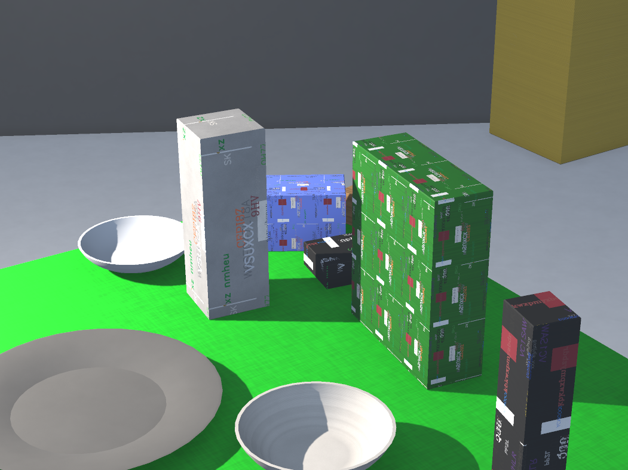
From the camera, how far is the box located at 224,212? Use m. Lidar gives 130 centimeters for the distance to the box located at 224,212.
1.3 meters
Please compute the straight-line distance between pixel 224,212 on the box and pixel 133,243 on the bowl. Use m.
0.255 meters
